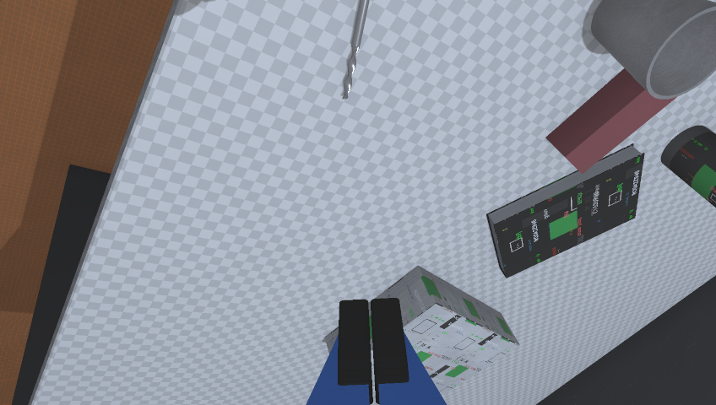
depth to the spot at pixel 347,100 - 38.4 cm.
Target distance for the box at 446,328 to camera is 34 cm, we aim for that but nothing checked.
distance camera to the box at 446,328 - 58.1 cm.
